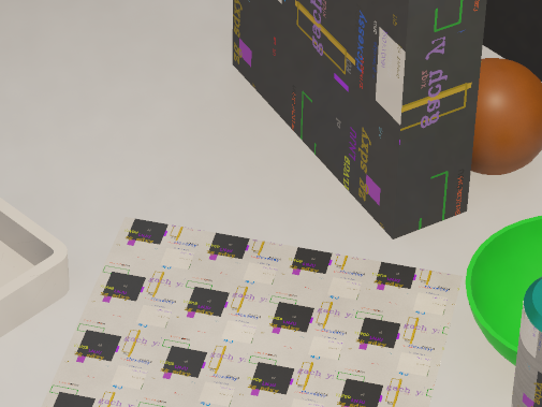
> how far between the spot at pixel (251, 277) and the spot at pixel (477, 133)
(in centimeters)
~16 centimetres
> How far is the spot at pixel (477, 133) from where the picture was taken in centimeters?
~136 centimetres
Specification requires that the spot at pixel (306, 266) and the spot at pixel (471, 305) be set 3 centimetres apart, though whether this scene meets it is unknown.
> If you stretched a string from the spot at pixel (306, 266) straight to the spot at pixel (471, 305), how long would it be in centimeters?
~12 centimetres
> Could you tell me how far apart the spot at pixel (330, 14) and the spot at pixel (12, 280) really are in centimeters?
~25 centimetres
